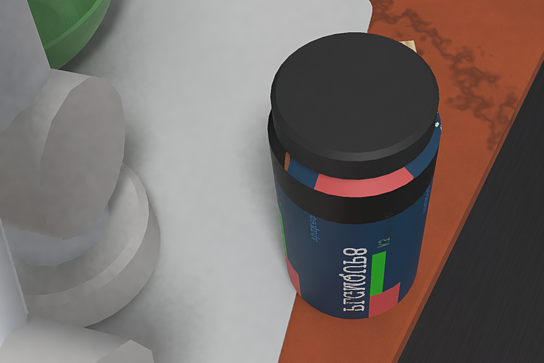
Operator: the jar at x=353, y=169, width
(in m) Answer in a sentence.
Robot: The width of the jar at x=353, y=169 is 0.06 metres.
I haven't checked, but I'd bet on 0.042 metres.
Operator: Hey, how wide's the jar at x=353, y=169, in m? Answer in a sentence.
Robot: The span of the jar at x=353, y=169 from edge to edge is 0.06 metres.
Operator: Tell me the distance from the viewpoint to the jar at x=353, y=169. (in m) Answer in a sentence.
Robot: The camera is separated from the jar at x=353, y=169 by 0.243 metres.
